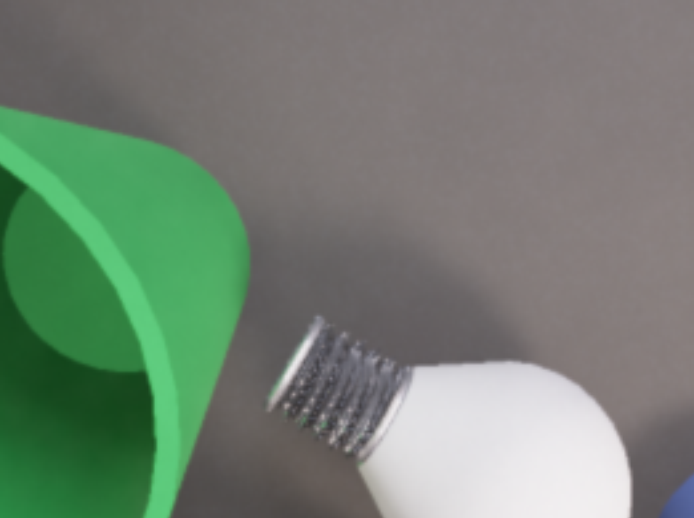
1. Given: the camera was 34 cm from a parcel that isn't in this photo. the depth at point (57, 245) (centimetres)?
About 21.5 cm
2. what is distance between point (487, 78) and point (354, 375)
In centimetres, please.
About 8.2 cm
